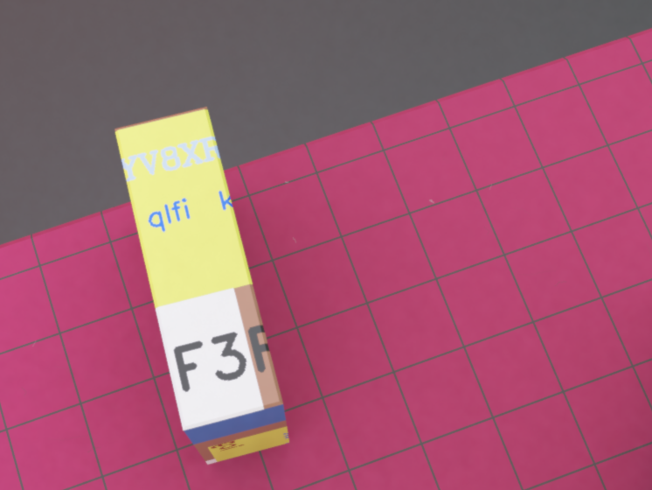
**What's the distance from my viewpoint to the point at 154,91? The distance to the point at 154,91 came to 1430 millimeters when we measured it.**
1430 millimeters.

